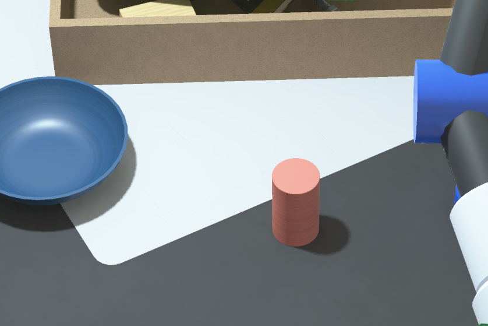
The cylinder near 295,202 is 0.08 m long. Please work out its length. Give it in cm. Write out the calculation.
True span ≈ 8.0 cm (as stated)
Answer: 8.0 cm
